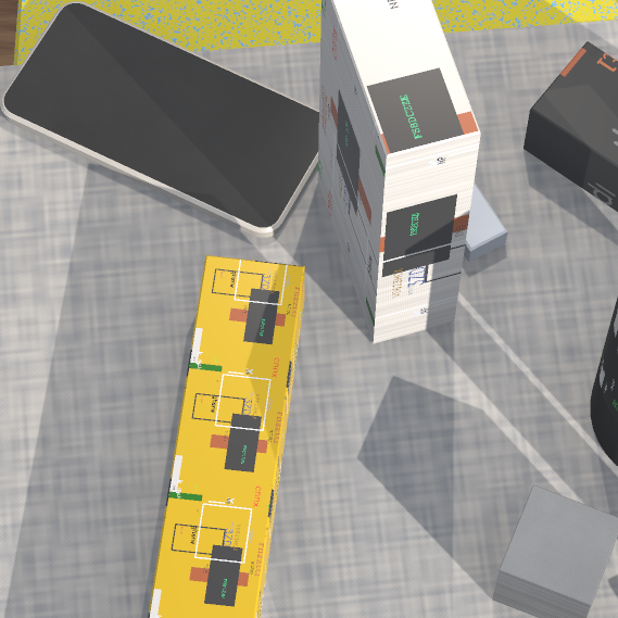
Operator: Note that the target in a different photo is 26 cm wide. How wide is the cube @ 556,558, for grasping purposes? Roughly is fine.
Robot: 4 cm.
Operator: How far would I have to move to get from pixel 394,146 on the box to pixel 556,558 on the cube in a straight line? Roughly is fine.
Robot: 20 cm.
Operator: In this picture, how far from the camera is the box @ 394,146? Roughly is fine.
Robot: 99 cm.
